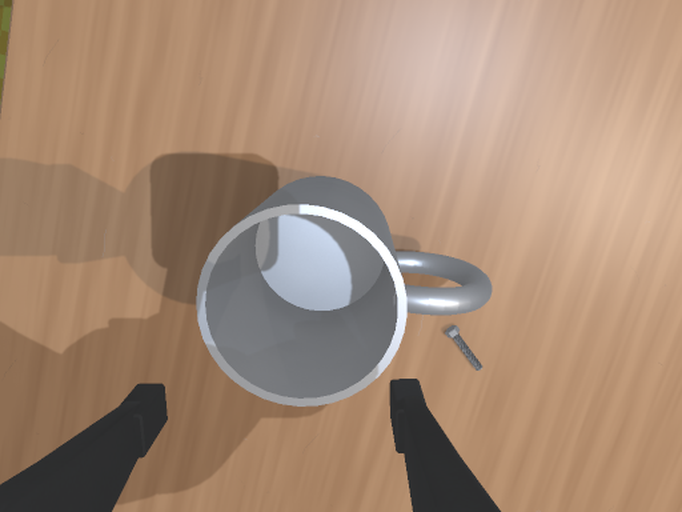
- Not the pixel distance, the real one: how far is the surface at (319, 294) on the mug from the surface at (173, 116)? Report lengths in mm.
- ~110 millimetres.
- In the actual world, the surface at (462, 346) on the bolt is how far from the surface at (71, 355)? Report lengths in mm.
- ~203 millimetres.
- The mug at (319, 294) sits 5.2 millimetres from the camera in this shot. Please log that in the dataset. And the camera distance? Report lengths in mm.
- That 5.2 millimetres doesn't fit this picture. I'd estimate 292 millimetres.
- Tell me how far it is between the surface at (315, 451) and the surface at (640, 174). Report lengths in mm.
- ~215 millimetres.
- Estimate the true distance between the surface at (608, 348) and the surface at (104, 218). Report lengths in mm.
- ~261 millimetres.
